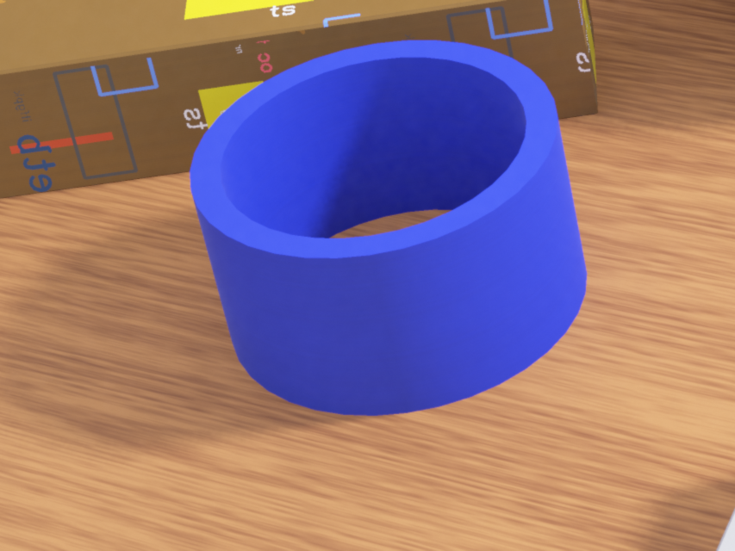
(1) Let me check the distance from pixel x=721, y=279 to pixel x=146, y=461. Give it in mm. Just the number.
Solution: 148
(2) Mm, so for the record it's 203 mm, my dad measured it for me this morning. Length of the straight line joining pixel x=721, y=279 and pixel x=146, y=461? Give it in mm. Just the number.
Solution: 203
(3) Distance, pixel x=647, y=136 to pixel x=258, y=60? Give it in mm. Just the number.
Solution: 143
